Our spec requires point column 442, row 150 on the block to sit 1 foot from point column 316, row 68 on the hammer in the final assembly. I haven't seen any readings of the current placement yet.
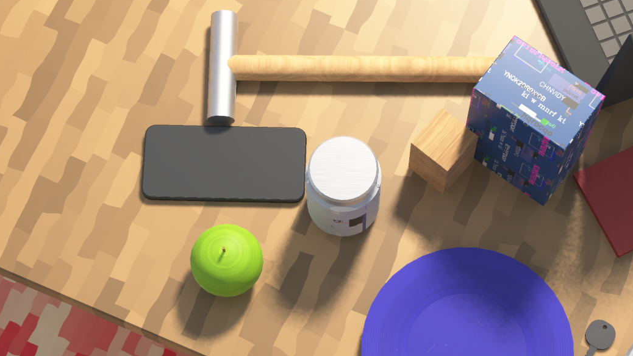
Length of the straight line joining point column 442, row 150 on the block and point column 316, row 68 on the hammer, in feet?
0.5 feet.
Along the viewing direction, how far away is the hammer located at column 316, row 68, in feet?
5 feet.
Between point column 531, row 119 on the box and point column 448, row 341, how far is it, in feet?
0.8 feet.
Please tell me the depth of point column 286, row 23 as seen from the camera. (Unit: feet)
5.2 feet.
